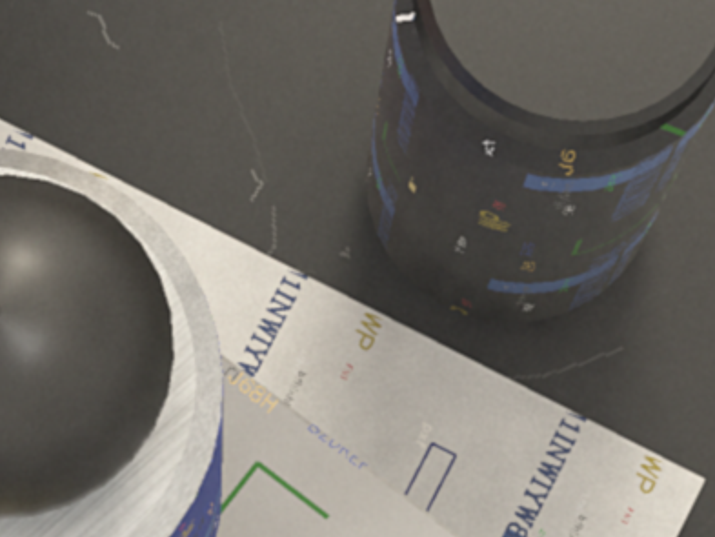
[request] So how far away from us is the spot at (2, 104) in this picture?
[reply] The depth is 30.2 inches.
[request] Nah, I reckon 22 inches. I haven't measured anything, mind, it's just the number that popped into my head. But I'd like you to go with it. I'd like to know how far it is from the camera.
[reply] It's 30.2 inches away.
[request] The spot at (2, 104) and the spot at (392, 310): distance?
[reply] Just about 3.7 inches.
